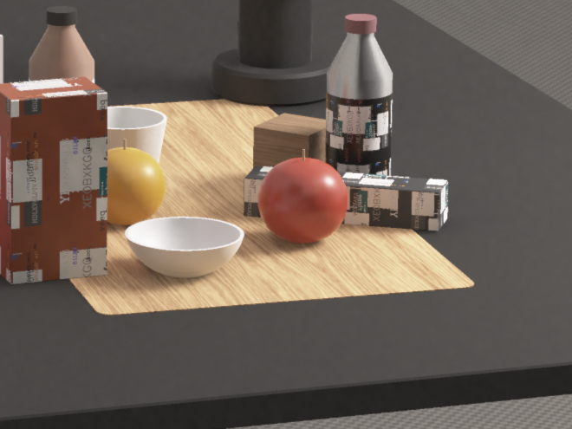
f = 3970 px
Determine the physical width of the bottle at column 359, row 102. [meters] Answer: 0.06 m
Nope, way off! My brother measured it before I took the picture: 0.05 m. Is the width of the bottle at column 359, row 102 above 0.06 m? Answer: No
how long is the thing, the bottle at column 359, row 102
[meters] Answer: 0.12 m
